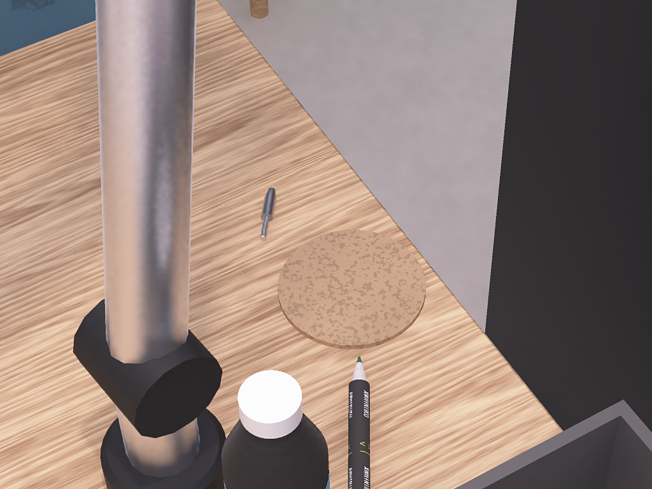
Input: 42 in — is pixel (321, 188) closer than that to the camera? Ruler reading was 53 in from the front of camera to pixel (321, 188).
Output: No
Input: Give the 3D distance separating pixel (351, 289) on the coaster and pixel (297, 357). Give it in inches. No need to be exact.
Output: Approx. 3 in
